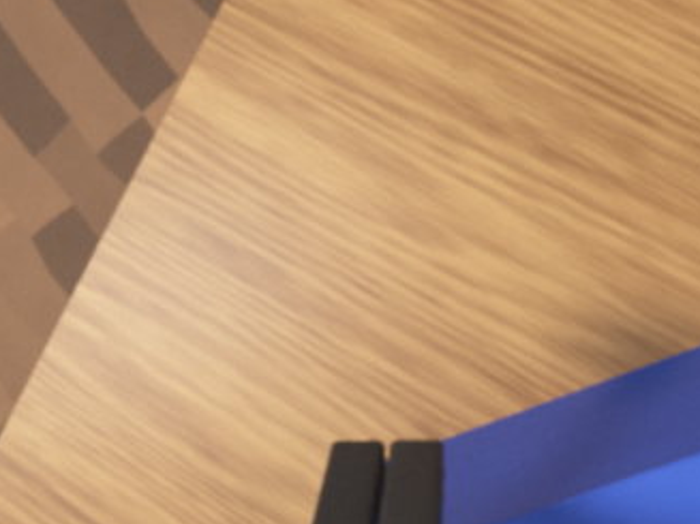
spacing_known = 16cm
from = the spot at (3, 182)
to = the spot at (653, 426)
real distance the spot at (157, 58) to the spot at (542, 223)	10cm
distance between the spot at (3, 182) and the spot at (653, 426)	16cm
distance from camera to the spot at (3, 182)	17cm
